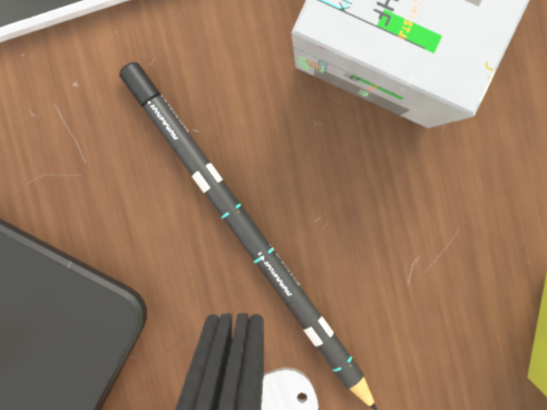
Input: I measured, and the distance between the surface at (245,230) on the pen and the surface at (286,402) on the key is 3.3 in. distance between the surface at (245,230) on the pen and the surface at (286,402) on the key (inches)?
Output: 3.3 in
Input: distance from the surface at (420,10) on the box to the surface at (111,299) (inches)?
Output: approx. 7 in
